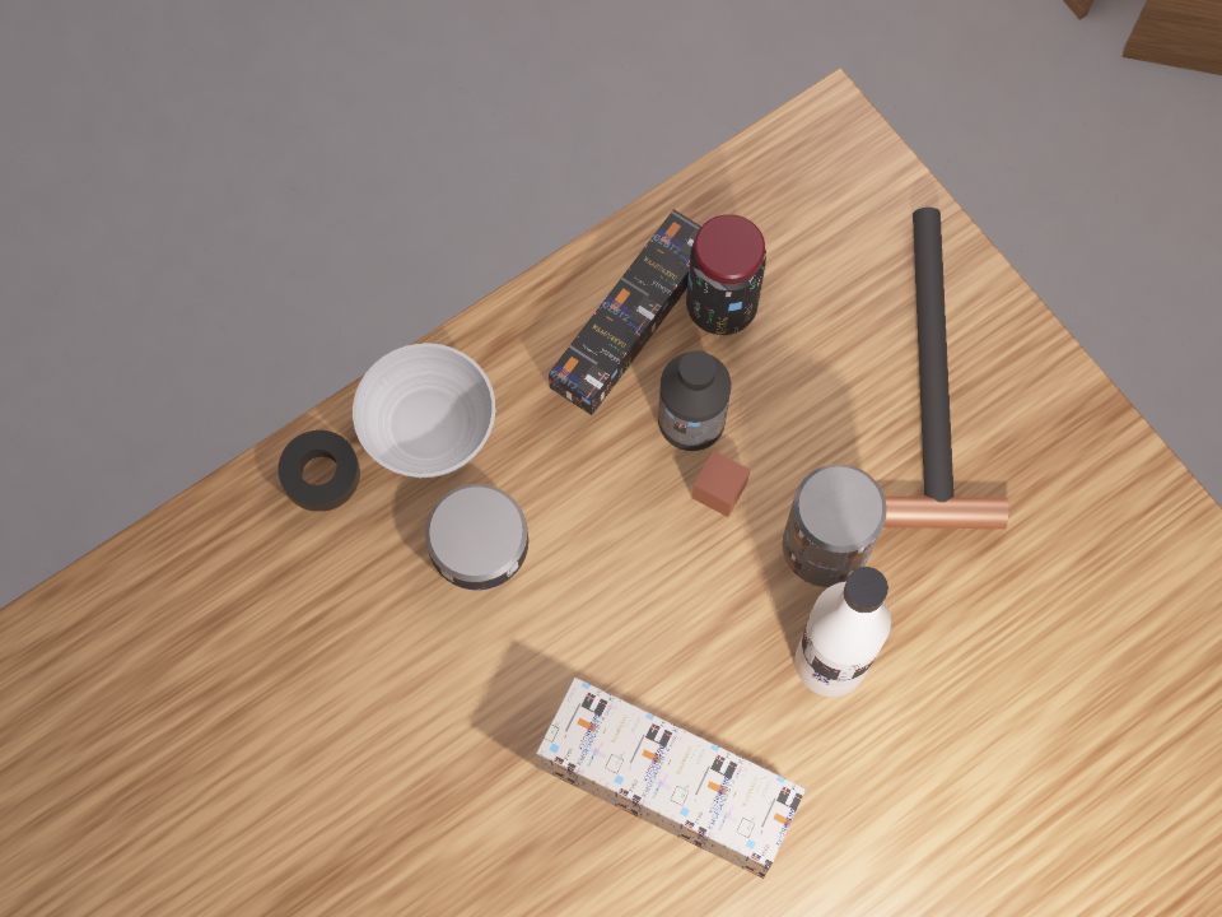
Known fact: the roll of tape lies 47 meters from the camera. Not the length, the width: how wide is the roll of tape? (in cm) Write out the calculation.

47 meters can't be right, so I'll go by the picture.
Depth ≈ 157.9 cm
Edges: (283, 488), (354, 453)
Size in pixels = √((354 − 283)² + (488 − 453)²) = 79 px
Focal length ≈ 1860 px
Real size = depth × size in pixels ÷ focal length = 157.9 × 79 ÷ 1860 = 6.7 cm
